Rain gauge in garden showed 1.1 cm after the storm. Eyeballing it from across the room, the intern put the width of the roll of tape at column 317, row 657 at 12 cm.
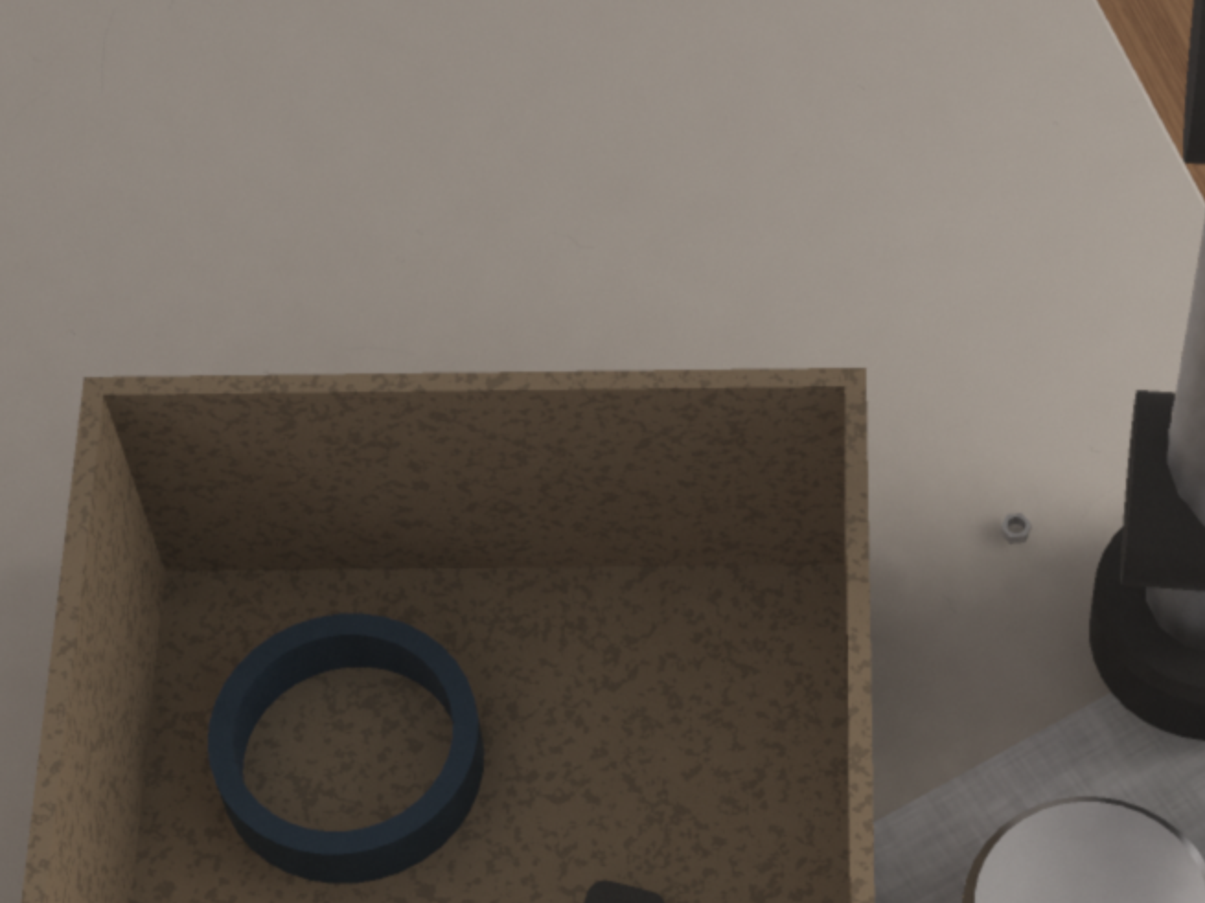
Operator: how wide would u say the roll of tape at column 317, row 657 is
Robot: 9 cm
